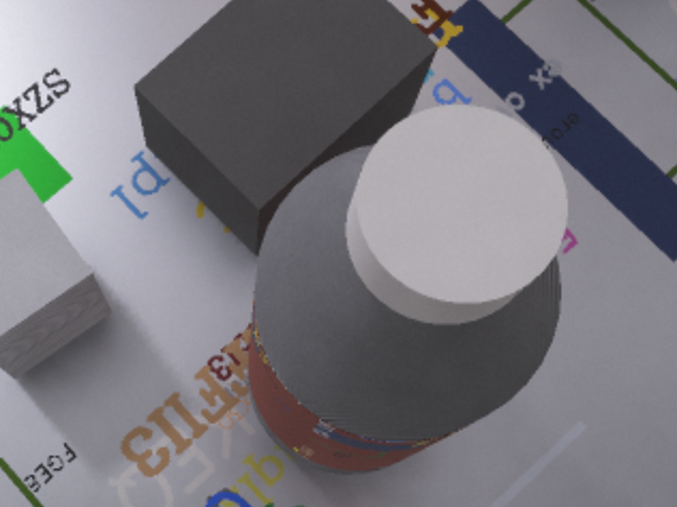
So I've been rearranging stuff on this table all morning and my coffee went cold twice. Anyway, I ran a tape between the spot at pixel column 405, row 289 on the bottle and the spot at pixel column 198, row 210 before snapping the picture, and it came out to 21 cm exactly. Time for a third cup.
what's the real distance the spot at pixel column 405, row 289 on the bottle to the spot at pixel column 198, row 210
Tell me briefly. 21 cm, going by the figure you gave.
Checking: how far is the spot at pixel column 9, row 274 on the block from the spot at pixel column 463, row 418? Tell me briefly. 16.4 cm
